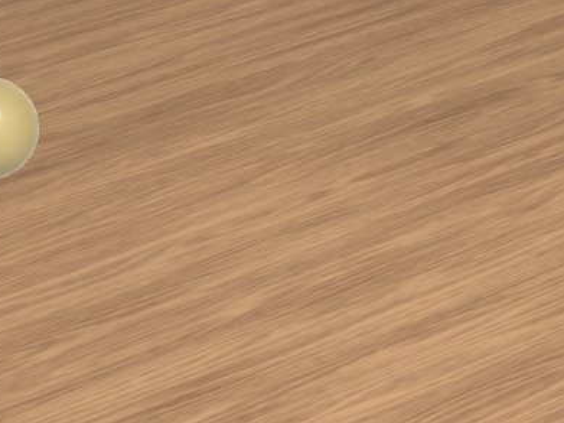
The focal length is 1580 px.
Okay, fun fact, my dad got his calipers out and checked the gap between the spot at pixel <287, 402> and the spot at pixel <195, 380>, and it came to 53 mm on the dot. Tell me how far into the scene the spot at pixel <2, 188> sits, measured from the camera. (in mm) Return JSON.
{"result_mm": 1015}
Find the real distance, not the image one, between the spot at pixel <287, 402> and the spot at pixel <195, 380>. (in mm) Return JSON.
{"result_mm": 53}
